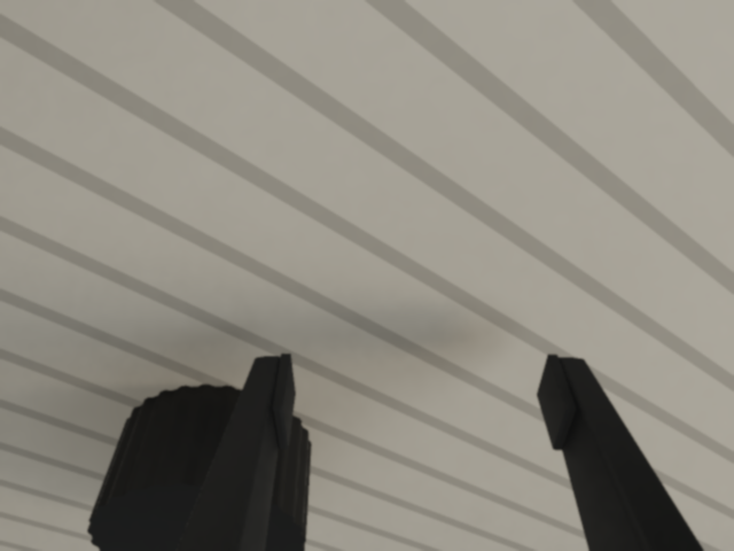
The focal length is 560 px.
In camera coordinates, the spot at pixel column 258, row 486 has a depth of 9.4 cm.
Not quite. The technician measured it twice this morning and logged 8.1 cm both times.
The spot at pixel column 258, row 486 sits 8.1 cm from the camera.
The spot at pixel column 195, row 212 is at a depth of 9.5 cm.
